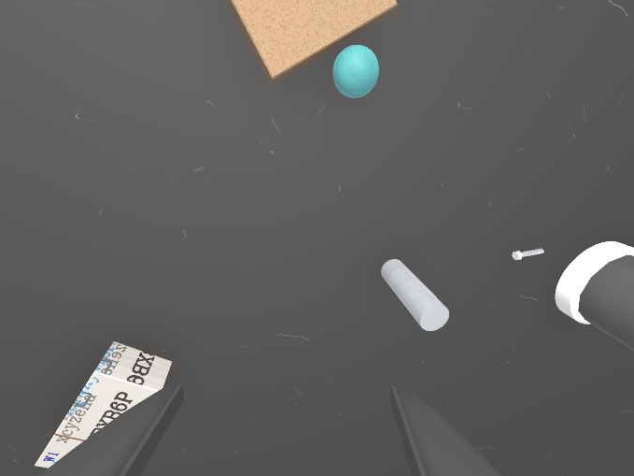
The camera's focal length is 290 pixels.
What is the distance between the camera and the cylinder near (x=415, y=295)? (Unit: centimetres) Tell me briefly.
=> 20.1 centimetres.
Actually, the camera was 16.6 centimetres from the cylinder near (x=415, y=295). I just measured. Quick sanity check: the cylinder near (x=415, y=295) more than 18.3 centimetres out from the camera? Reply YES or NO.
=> NO.
